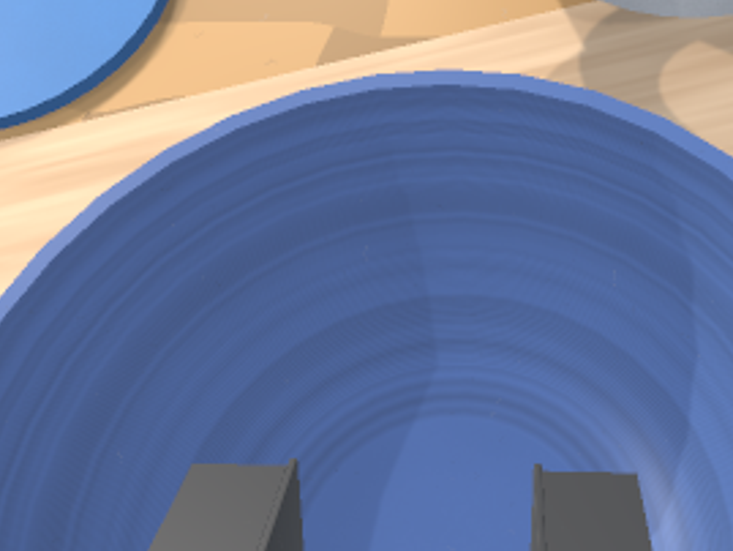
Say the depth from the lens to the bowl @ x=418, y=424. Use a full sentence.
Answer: Seen from the camera, the bowl @ x=418, y=424 lies at a depth of 7.3 inches.
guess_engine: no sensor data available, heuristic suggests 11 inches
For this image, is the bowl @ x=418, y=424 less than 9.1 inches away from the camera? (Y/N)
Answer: Y
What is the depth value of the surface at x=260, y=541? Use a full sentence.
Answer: The z-distance from the camera to the surface at x=260, y=541 is 4.4 inches.
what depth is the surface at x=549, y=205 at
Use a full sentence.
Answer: The surface at x=549, y=205 sits 6.7 inches from the camera.
